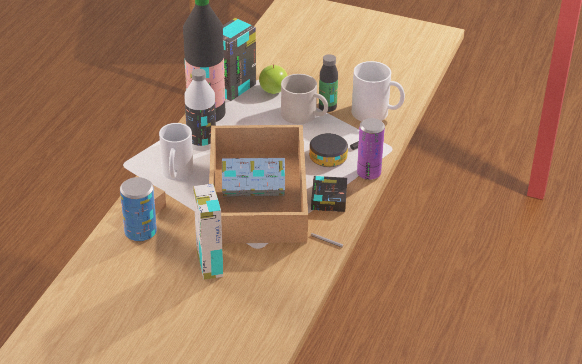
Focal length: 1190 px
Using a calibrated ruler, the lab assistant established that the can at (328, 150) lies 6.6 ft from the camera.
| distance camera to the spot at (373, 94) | 6.8 ft |
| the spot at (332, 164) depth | 6.6 ft |
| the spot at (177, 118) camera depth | 10.8 ft |
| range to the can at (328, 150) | 6.6 ft |
